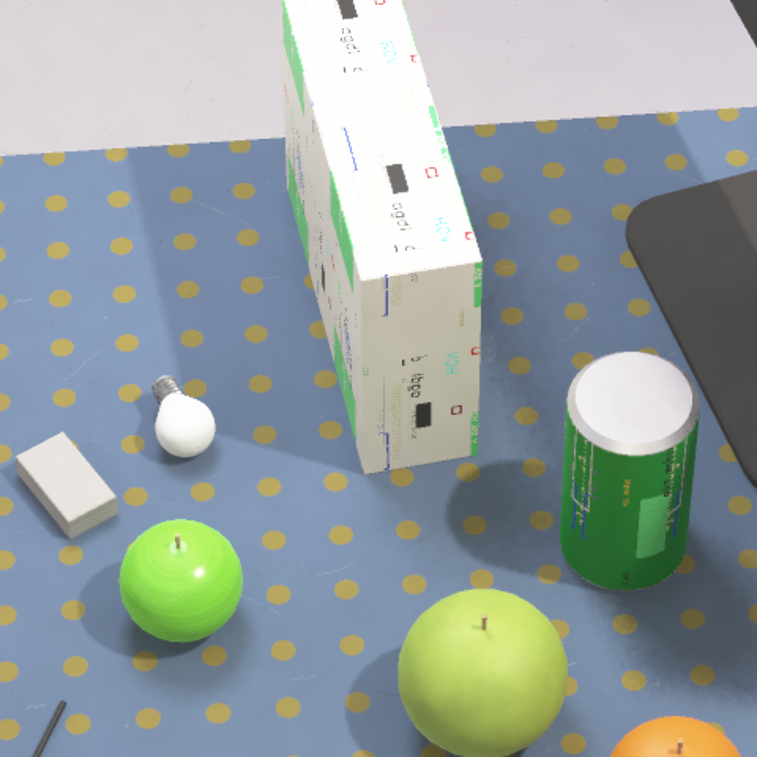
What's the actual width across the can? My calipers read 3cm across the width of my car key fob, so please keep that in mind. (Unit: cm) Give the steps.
Distance from the camera ≈ 183.7 cm
Opposite edges: (563, 467), (692, 475)
Size in pixels = √((692 - 563)² + (475 - 467)²) = 129 px
Focal length ≈ 3670 px
Actual size = distance from the camera × size in pixels / focal length = 183.7 × 129 / 3670 = 6.5 cm
